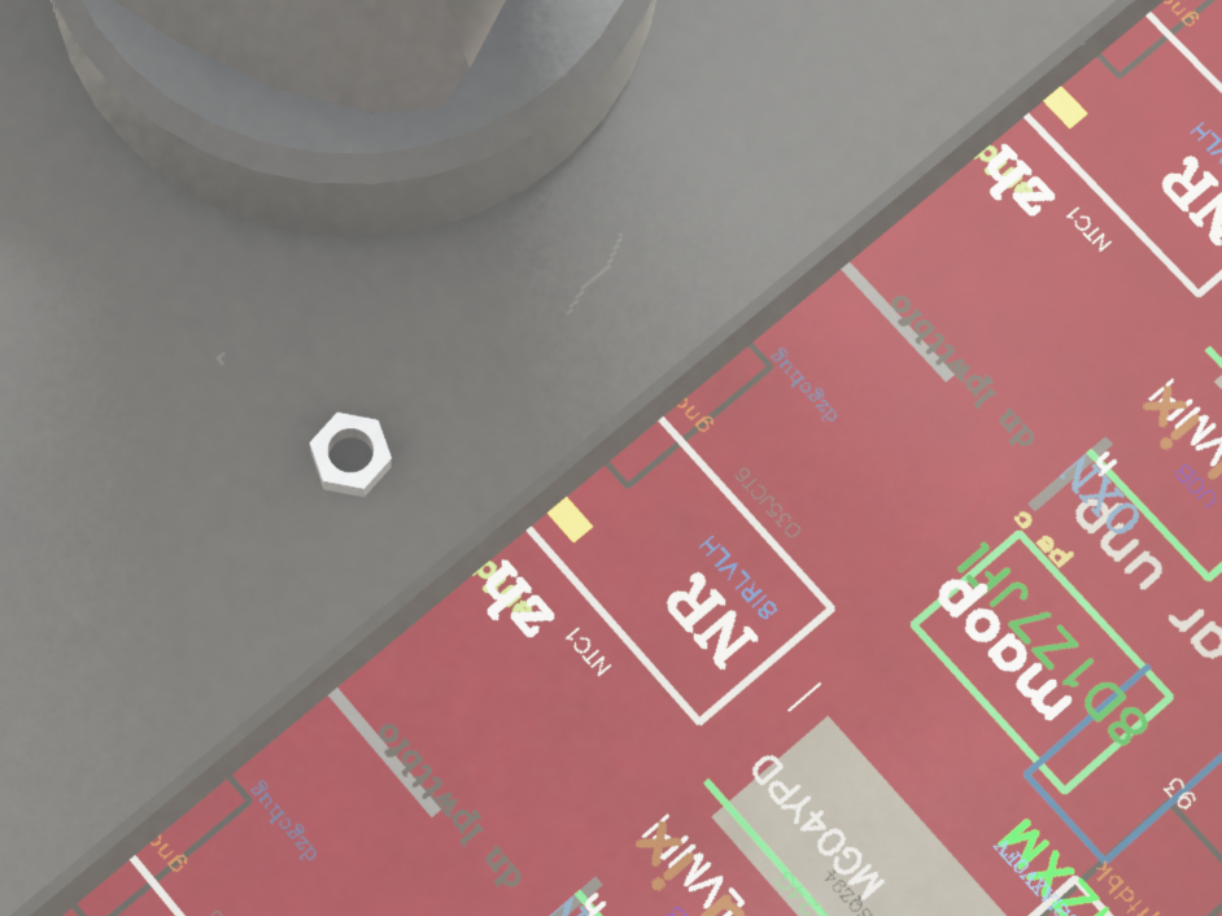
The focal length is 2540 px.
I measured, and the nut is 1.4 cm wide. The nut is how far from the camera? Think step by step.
Real span ≈ 1.4 cm (as stated)
Edges: (317, 466), (386, 442)
Apparent span = √((386 − 317)² + (466 − 442)²) = 73 px
Distance = focal length × real span / apparent span = 2540 × 1.4 / 73 = 48.7 cm
